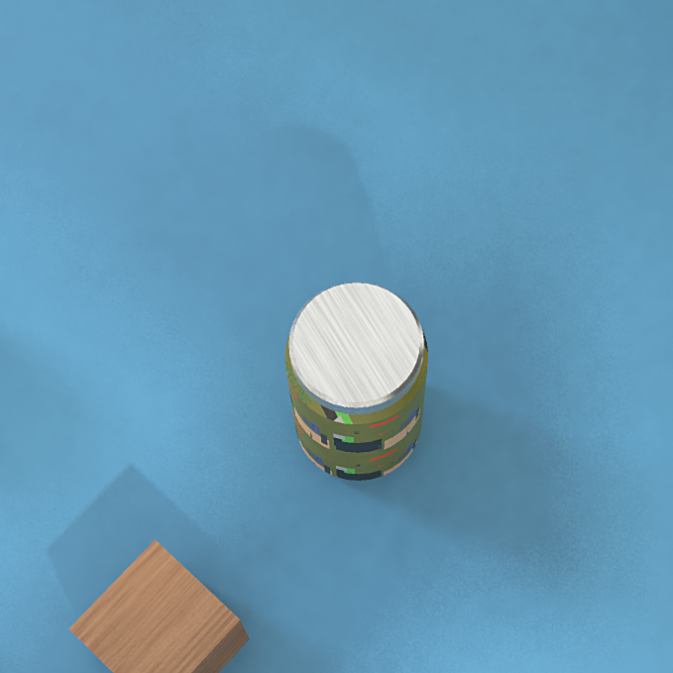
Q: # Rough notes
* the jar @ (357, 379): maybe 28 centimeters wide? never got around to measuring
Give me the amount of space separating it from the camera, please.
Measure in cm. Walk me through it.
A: Physical size: about 6.8 cm
Edges: (287, 380), (425, 380)
Size in pixels = 425 - 287 = 138 px
Focal length: about 1480 px
Distance = focal length * physical size / size in pixels = 1480 * 6.8 / 138 = 72.9 cm
